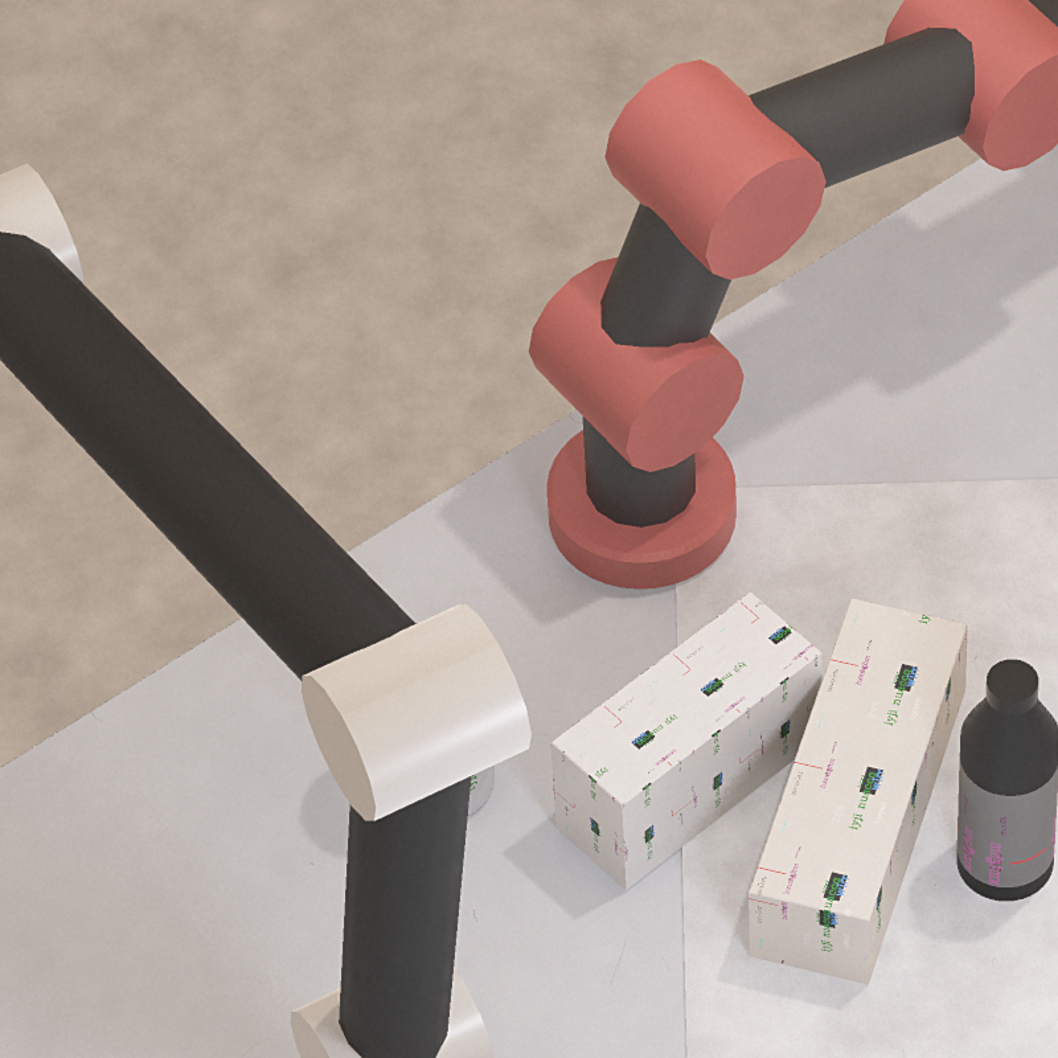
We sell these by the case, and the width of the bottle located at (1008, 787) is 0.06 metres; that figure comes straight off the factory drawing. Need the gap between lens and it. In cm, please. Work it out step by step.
True size = 6.0 cm (given)
Opposite edges: (959, 778), (1057, 782)
Size in the image = sqrt((1057 - 959)**2 + (782 - 778)**2) = 98 px
Focal length ~ 5990 px
Distance from the camera = focal length * true size / size in the image = 5990 * 6.0 / 98 = 366.7 cm
